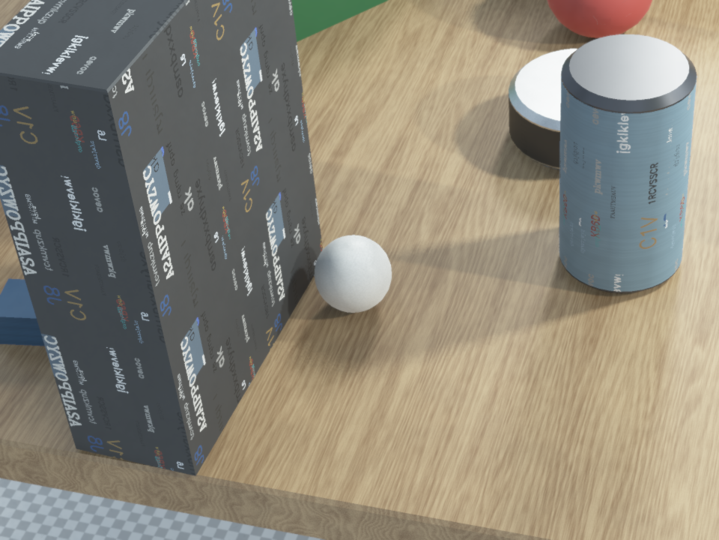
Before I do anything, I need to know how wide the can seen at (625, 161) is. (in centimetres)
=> around 6.4 cm
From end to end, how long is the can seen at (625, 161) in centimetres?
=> around 13.3 cm
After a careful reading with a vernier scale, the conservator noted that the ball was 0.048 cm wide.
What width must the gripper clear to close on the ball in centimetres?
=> About 3.9 cm, going by the photo. Is 0.048 cm a typo?
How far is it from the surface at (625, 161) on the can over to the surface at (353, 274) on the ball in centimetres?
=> around 14.7 cm
